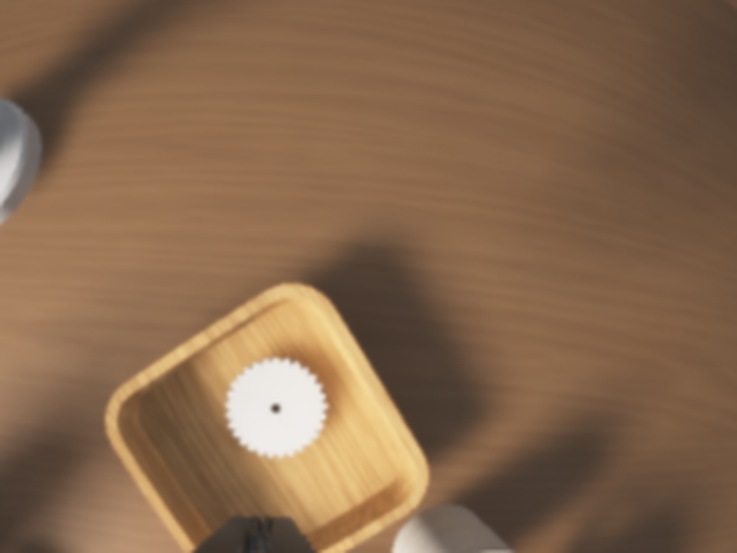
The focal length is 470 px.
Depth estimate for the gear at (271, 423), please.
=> 0.226 m
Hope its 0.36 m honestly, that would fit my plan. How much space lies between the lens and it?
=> 0.226 m
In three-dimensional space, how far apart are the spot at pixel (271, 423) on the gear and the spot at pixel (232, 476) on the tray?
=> 0.04 m
